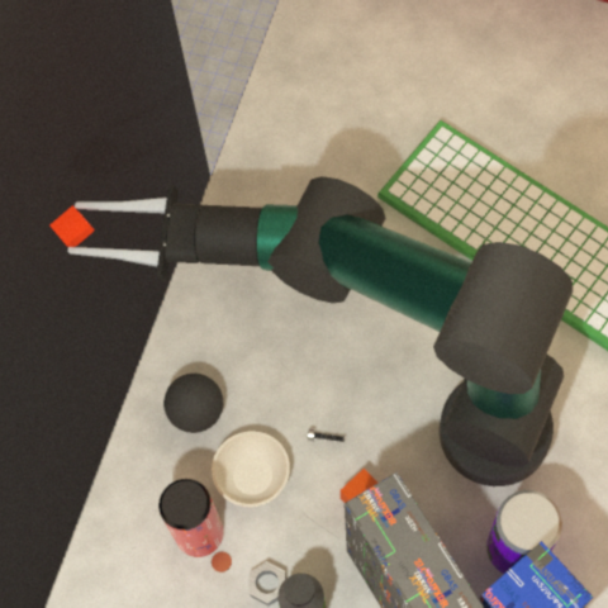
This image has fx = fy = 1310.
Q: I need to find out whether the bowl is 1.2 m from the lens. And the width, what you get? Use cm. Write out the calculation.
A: Distance ≈ 143.9 cm
Endpoints: (223, 496), (278, 441)
Size in the image = √((278 - 223)² + (496 - 441)²) = 78 px
Actual size = distance × size in the image / focal length = 143.9 × 78 / 1310 = 8.6 cm
